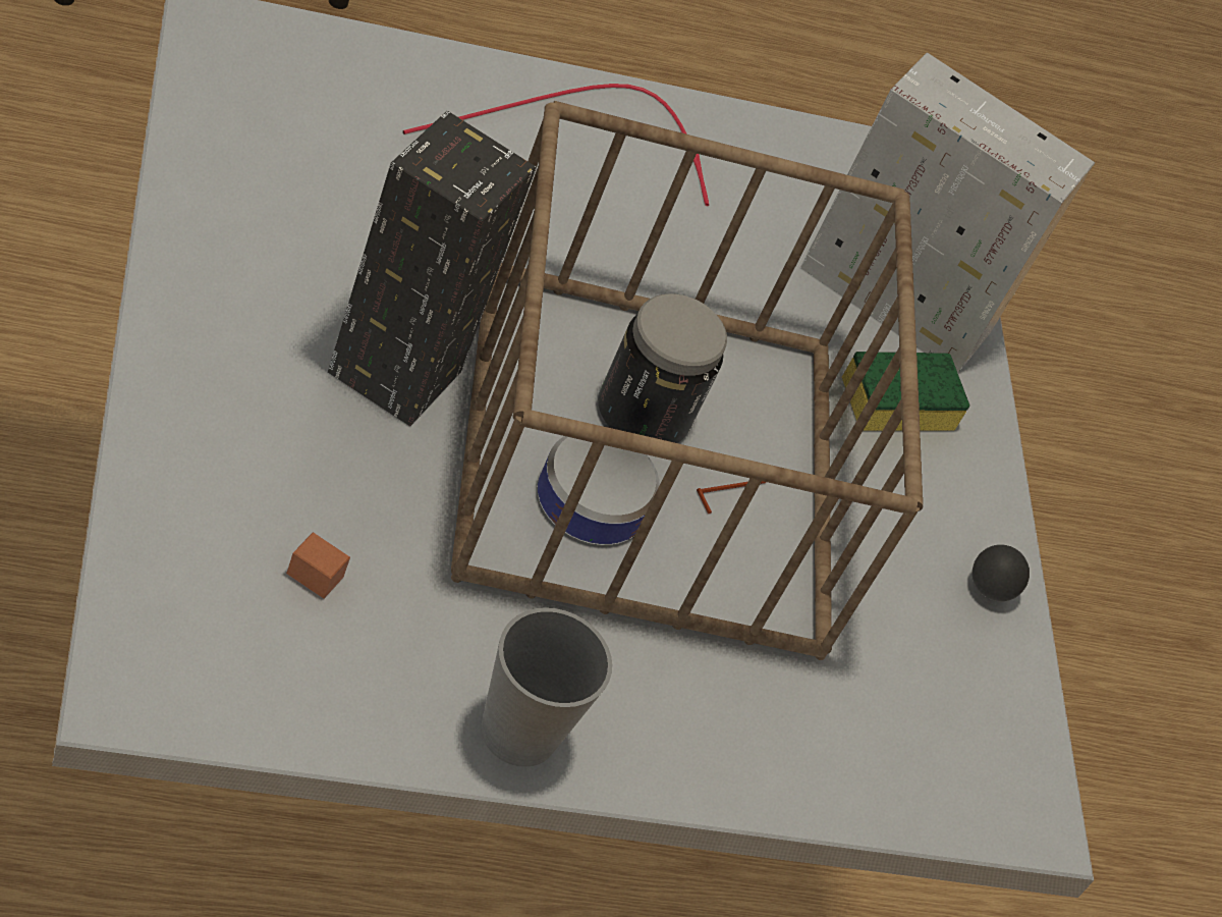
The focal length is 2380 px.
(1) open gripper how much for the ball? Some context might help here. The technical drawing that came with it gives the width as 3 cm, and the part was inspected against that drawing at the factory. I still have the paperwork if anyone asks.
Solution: I'll go with the given 3 cm.
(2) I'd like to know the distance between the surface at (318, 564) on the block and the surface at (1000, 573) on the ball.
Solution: 37 cm
